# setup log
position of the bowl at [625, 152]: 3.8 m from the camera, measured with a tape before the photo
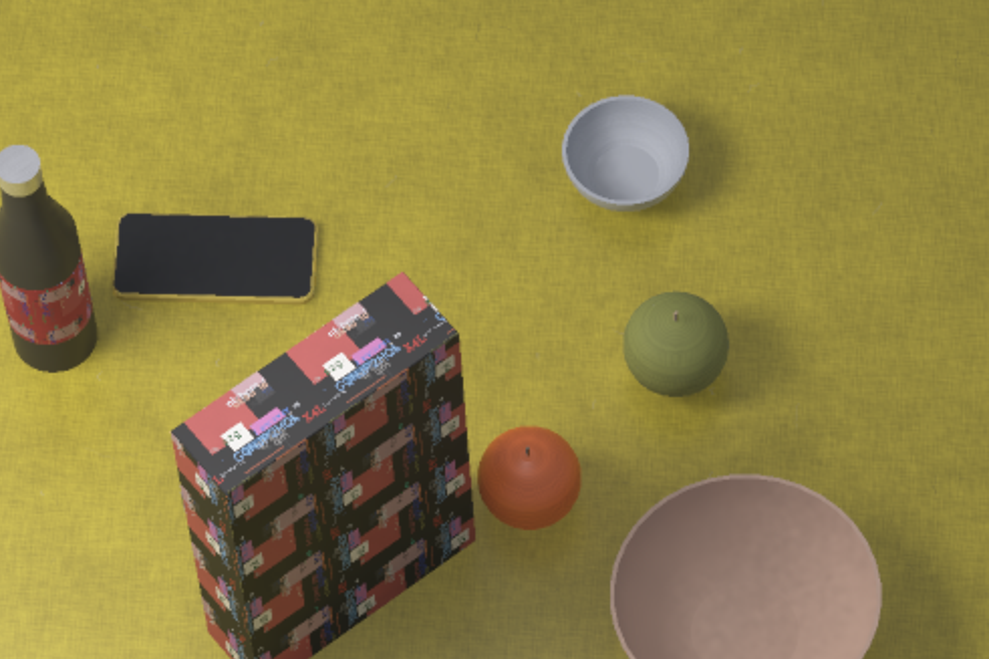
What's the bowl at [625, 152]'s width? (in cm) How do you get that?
Depth = 380.0 cm (from the question)
Endpoints: (562, 154), (687, 154)
Apparent span = 687 - 562 = 125 px
Focal length ≈ 5240 px
Real span = depth * apparent span / focal length = 380.0 * 125 / 5240 = 9.1 cm
